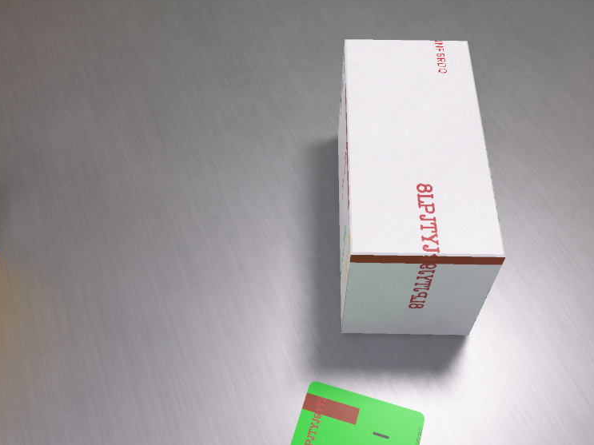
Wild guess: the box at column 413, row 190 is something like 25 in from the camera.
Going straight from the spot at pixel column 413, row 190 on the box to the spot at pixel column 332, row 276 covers 3.2 in.
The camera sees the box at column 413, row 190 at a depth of 11.4 in.
